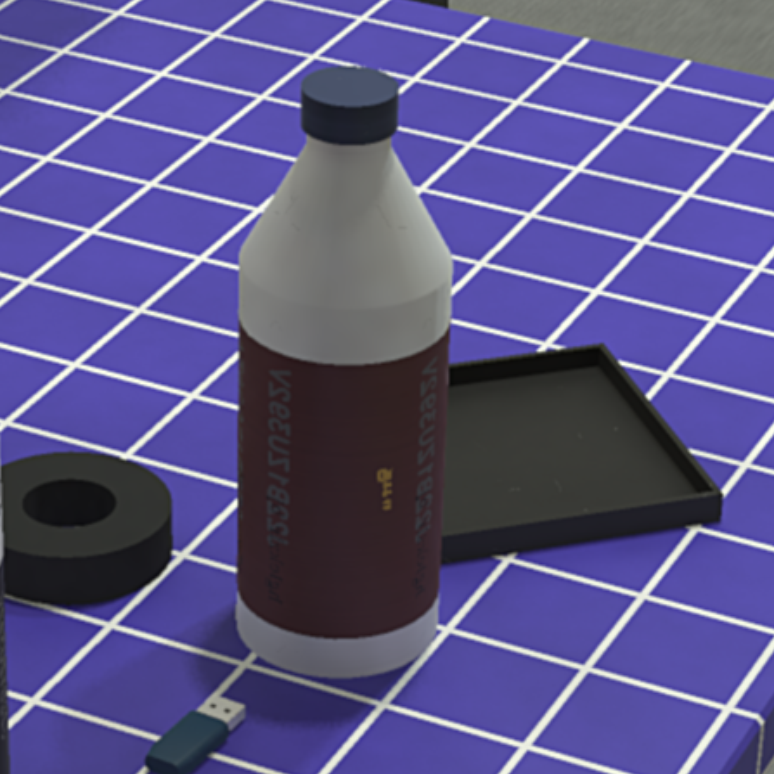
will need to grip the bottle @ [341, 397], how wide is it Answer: Around 0.066 m, I'd say.
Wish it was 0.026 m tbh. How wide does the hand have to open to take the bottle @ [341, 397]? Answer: The bottle @ [341, 397]: about 0.066 m.
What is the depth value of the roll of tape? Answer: The roll of tape sits about 1.151 m away.
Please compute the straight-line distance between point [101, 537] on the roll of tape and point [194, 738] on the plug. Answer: Roughly 0.106 m in a straight line.
